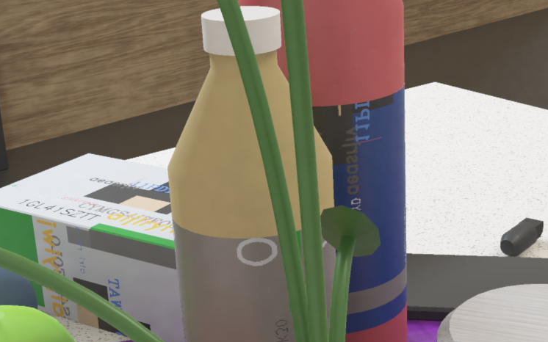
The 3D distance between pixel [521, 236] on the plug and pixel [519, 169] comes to 16.9 centimetres.
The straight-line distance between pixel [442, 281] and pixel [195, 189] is 24.8 centimetres.
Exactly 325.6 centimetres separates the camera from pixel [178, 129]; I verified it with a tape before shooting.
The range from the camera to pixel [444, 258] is 59.5 centimetres.
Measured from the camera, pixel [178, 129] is 325.6 centimetres away.
